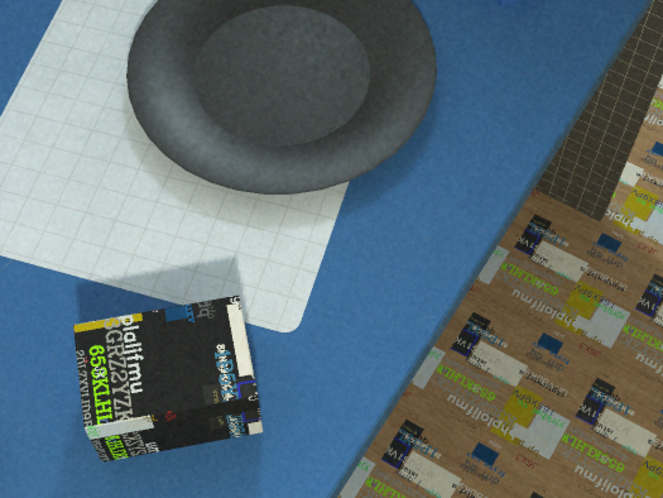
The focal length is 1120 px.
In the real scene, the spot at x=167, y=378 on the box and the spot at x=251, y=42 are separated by 339 mm, point to point.
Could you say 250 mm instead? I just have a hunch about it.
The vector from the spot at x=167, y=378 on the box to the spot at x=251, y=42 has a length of 339 mm.
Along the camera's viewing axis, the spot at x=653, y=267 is 1546 mm out.
